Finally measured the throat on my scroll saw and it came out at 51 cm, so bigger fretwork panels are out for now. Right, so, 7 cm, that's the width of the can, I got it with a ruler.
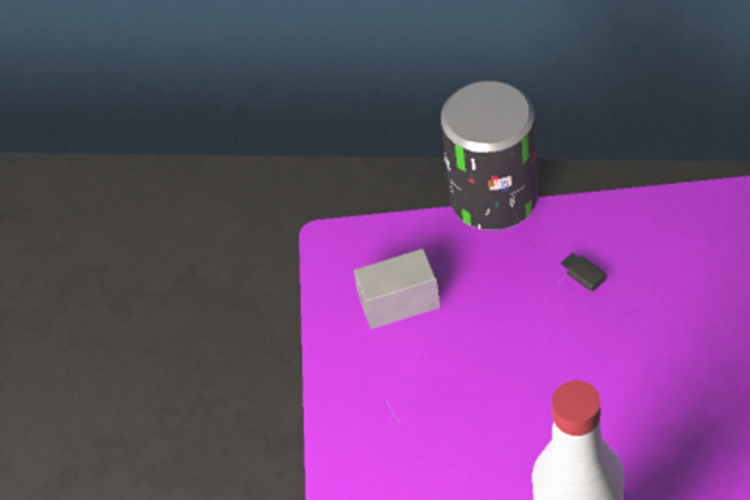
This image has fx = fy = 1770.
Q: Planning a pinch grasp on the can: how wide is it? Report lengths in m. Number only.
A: 0.07
